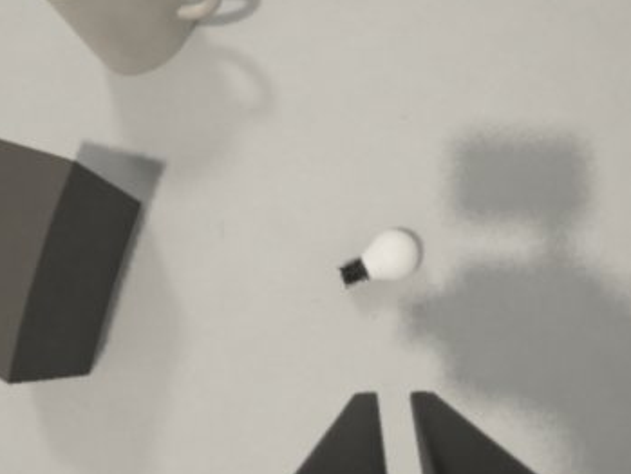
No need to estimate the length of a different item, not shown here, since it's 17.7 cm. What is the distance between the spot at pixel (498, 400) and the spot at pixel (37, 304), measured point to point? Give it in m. approx. 0.244 m
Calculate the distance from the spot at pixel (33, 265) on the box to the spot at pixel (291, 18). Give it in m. approx. 0.22 m
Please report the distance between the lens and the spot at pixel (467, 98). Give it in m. approx. 0.272 m
